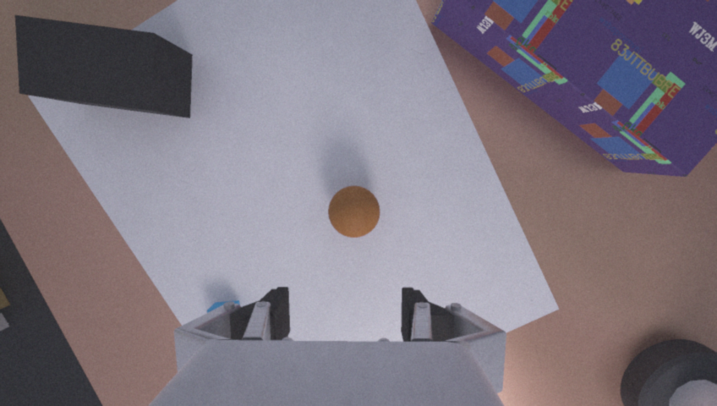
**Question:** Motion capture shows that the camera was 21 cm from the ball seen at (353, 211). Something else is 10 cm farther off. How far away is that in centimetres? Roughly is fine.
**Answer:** 31 cm

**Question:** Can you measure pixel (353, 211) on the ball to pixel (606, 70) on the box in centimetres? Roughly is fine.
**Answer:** 18 cm

